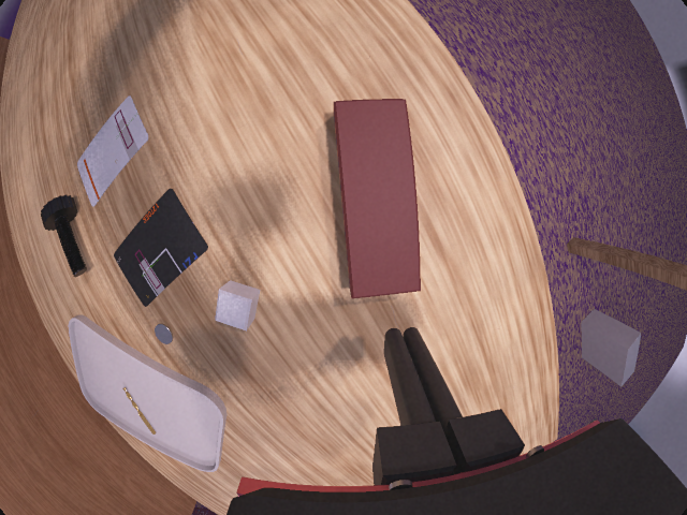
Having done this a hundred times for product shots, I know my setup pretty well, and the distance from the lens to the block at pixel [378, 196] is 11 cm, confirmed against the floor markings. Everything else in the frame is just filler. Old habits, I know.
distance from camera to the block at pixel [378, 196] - 11 cm
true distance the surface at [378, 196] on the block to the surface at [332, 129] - 4.5 cm
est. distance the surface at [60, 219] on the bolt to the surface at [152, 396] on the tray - 14.9 cm
